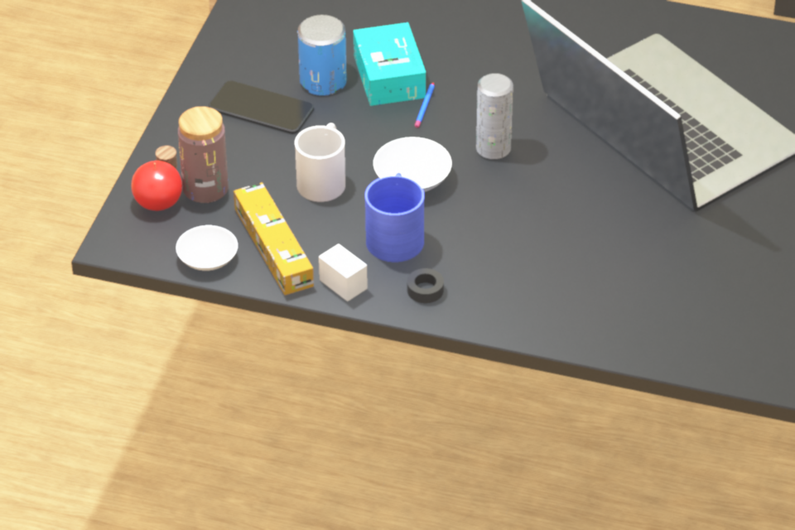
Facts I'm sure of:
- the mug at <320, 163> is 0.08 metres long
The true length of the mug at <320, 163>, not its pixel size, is 0.08 metres.
